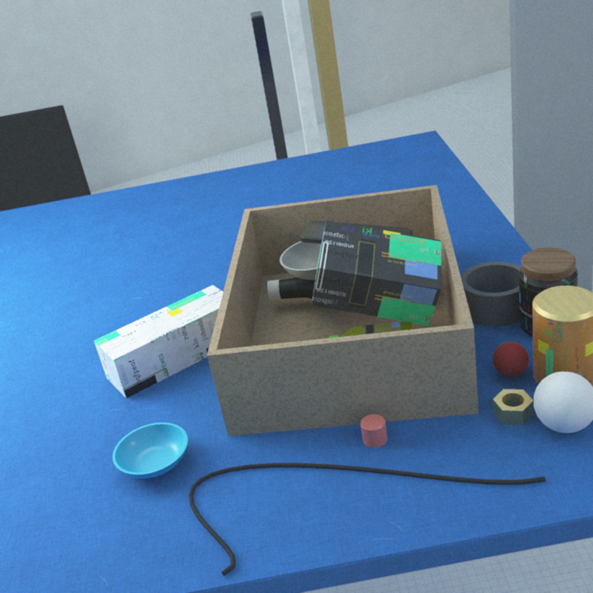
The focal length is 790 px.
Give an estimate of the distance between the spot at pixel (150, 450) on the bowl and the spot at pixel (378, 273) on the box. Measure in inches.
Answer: ~13.8 in
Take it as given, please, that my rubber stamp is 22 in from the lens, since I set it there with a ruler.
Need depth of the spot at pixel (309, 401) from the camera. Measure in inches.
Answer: About 36.4 in from the camera.
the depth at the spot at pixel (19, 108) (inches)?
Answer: Somewhere near 154.5 in.
